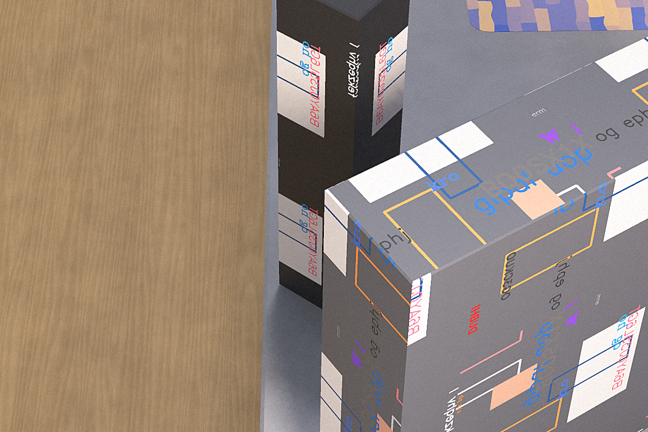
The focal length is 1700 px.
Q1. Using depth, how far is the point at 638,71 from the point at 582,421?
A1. 17.6 cm

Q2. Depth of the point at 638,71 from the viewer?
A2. 69.7 cm

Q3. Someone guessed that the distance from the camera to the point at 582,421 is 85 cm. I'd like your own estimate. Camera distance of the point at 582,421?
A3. 78.1 cm

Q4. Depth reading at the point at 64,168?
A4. 226.3 cm

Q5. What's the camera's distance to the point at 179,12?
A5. 248.2 cm

